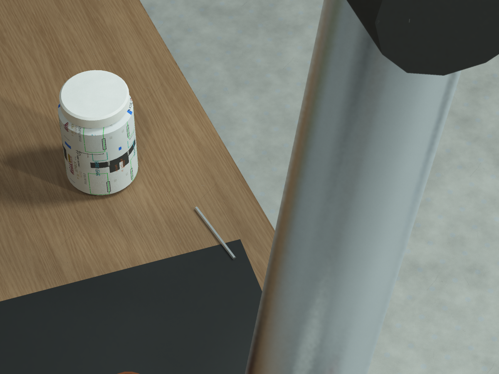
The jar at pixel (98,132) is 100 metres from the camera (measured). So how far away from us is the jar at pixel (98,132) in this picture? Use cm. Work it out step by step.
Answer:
100 metres can't be right, so I'll go by the picture.
Actual size ≈ 12.8 cm
Endpoints: (91, 70), (104, 194)
Size in the image = √((104 - 91)² + (194 - 70)²) = 125 px
Focal length ≈ 1510 px
Depth = focal length × actual size / size in the image = 1510 × 12.8 / 125 = 154.6 cm
